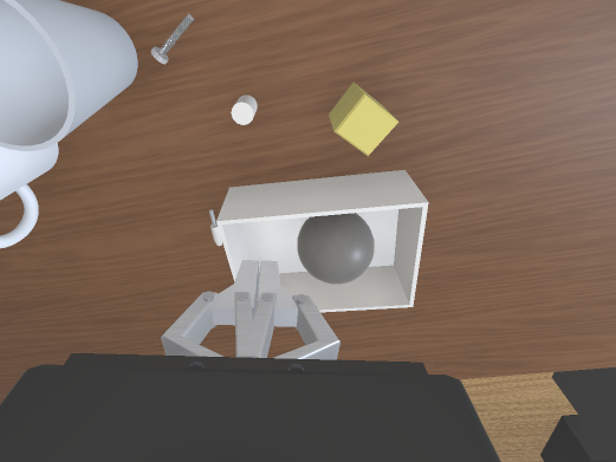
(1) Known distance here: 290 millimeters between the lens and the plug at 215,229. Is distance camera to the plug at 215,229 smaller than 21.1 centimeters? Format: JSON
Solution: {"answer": false}
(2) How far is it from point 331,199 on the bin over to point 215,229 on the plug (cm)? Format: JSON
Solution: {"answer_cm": 12.2}
